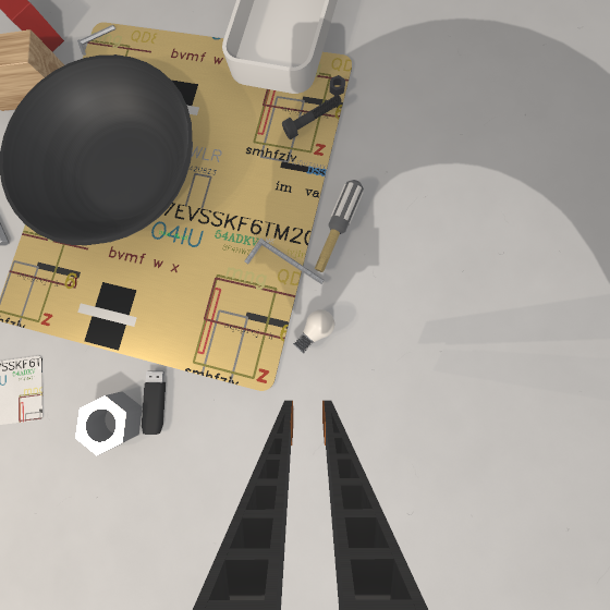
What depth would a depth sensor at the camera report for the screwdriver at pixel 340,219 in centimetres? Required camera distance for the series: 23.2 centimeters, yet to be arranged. Its depth is about 24.3 centimeters.
